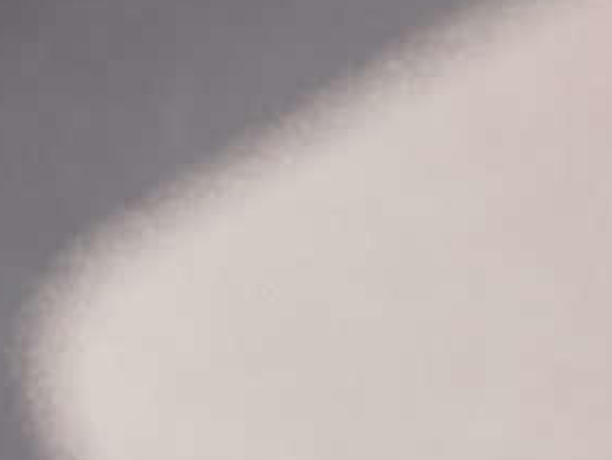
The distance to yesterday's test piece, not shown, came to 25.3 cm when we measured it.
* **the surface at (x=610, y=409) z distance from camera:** 28.4 cm.
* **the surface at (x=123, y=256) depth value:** 27.4 cm.
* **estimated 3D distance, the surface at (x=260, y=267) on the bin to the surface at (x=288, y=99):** 3.7 cm.
